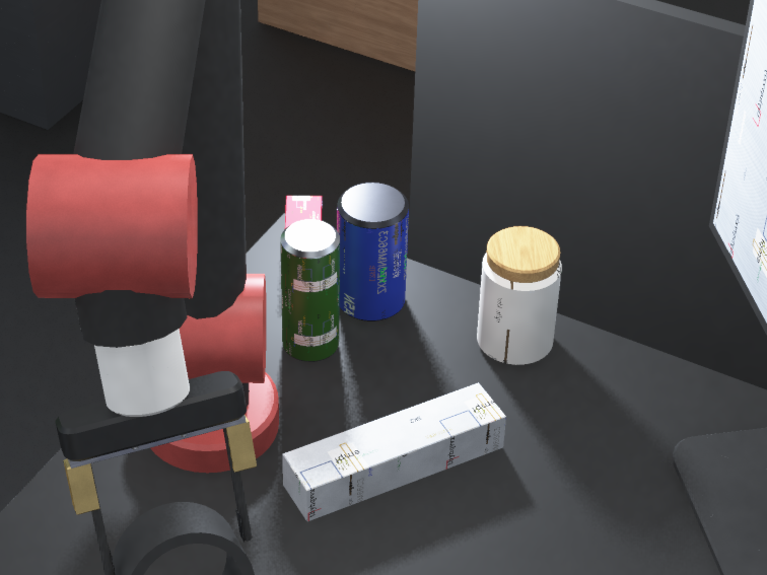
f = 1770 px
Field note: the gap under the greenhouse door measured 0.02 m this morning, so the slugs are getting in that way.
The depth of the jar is 1.57 m.
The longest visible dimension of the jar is 0.13 m.
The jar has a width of 0.07 m.
